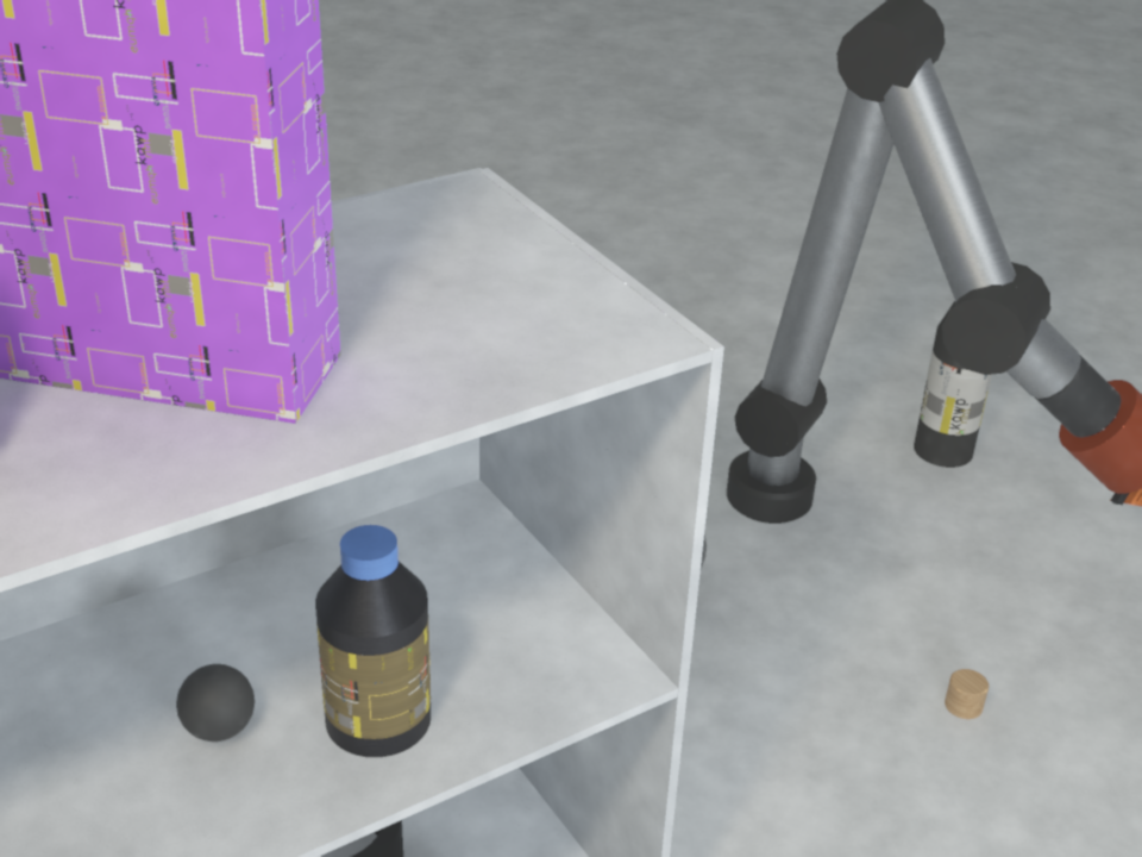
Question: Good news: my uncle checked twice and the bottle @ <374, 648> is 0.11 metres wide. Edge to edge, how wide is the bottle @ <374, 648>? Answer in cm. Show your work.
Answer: Real span = 11.0 cm (your figure)
No estimate is needed, so the answer is 11.0 cm.
